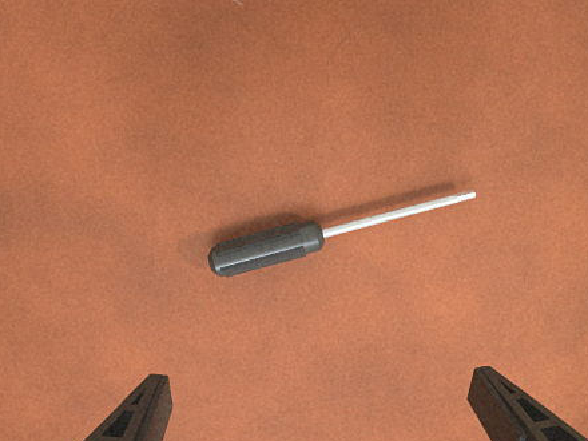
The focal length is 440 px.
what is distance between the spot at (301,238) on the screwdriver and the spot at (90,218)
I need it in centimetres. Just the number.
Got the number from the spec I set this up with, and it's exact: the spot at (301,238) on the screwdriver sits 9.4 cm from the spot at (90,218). 9.4
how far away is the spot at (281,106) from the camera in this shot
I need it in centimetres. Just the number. 17.5
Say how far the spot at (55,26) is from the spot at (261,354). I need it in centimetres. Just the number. 17.9
